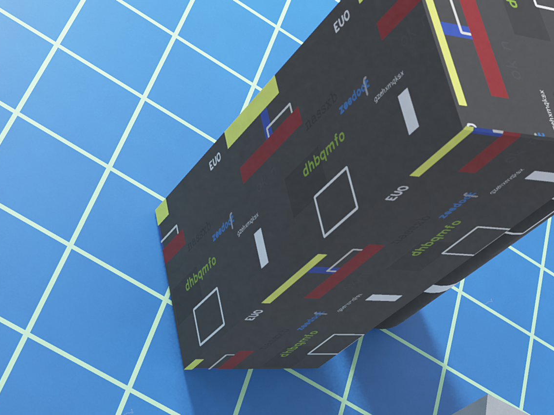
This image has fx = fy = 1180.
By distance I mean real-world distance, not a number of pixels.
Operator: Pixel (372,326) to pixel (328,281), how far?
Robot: 0.061 m.
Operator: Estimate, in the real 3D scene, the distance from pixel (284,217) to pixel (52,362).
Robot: 0.109 m.
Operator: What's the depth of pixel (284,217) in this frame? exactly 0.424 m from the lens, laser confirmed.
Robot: 0.424 m.
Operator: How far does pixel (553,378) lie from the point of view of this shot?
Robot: 0.588 m.
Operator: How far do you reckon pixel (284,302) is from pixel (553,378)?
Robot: 0.208 m.
